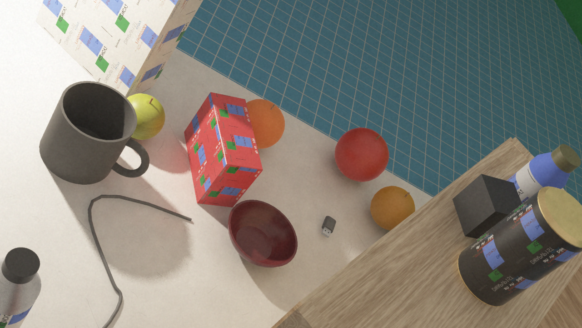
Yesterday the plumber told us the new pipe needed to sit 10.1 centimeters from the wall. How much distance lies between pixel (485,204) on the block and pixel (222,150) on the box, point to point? 33.4 centimeters
